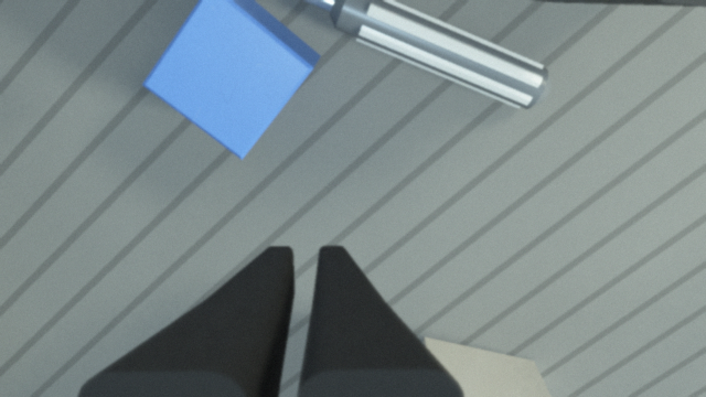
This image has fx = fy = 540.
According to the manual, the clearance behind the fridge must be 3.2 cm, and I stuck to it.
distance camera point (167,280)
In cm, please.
around 20.1 cm
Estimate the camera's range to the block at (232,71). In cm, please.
around 14.2 cm
